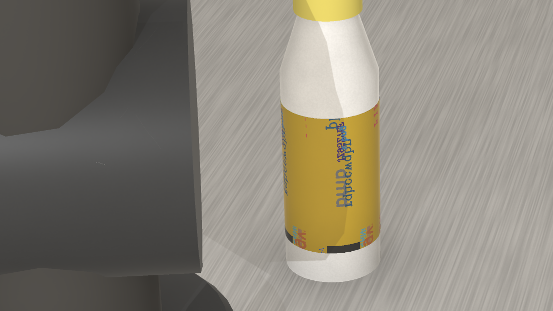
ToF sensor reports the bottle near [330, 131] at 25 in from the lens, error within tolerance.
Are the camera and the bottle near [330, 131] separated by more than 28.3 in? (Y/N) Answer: N
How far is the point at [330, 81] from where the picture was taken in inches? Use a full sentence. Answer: The z-distance from the camera to the point at [330, 81] is 24.7 in.
